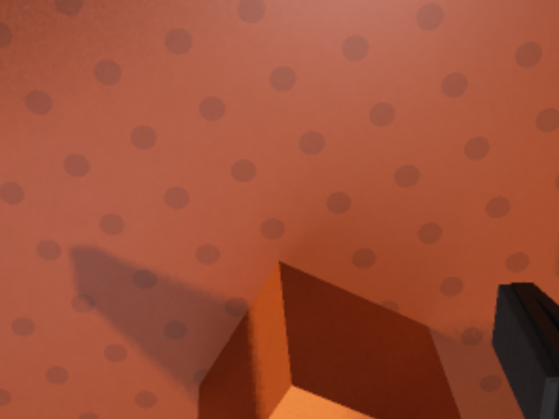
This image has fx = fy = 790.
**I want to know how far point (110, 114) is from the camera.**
5.2 inches

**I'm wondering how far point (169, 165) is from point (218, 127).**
0.4 inches

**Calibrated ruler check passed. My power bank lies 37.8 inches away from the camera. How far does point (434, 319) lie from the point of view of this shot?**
6.2 inches

